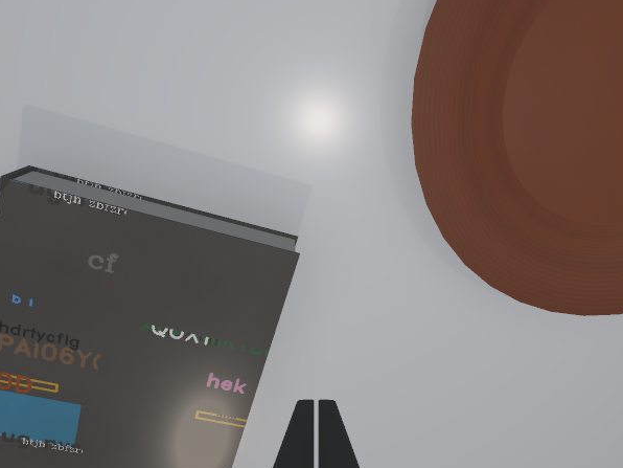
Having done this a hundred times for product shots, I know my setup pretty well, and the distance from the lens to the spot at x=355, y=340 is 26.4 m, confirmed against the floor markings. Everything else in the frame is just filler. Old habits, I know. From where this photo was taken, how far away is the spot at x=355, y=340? Roughly 26.4 cm. The 26.4 m figure must have the wrong number or unit.
